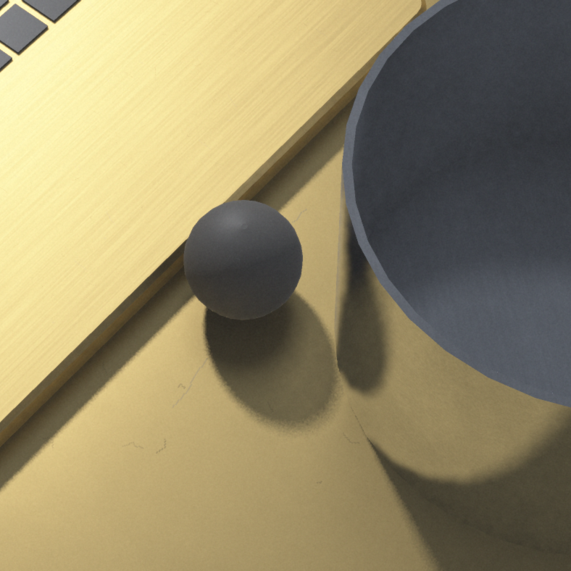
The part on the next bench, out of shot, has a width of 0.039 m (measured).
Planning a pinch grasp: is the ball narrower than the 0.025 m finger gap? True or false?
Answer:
False
